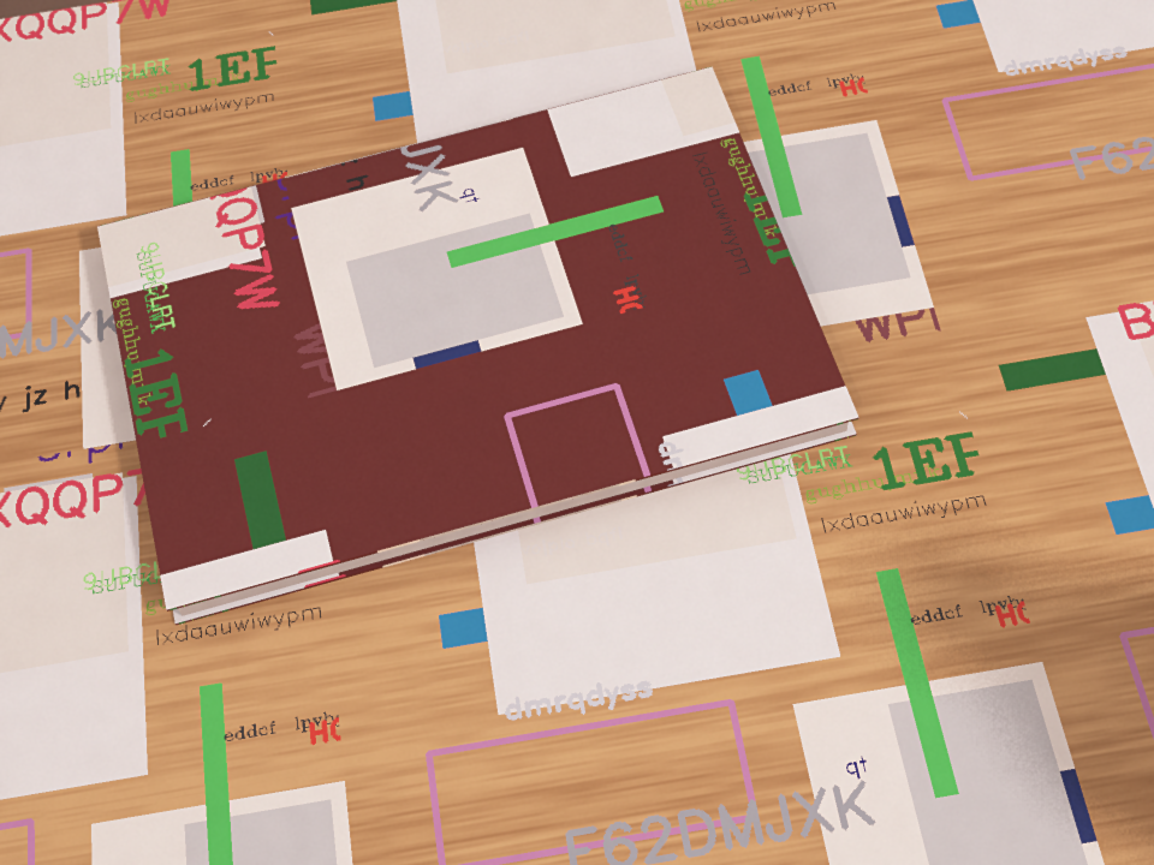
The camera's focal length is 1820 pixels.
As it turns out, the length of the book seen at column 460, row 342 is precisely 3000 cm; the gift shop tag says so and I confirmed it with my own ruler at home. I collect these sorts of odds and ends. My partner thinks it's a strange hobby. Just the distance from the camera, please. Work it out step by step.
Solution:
3000 cm can't be right, so I'll go by the picture.
True size: about 17.6 cm
Opposite edges: (134, 426), (786, 244)
Size in the image = sqrt((786 - 134)^2 + (426 - 244)^2) = 677 px
Depth = focal length * true size / size in the image = 1820 * 17.6 / 677 = 47.3 cm
